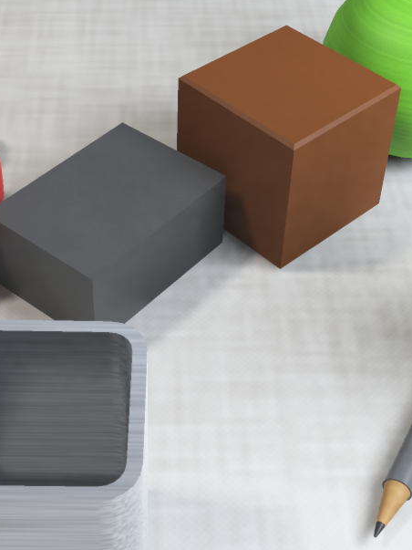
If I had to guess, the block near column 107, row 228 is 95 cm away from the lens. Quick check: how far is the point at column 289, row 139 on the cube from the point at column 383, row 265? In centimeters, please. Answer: 7.3
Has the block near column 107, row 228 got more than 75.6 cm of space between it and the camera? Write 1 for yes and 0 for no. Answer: 0
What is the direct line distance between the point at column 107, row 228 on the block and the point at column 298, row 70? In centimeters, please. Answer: 9.8
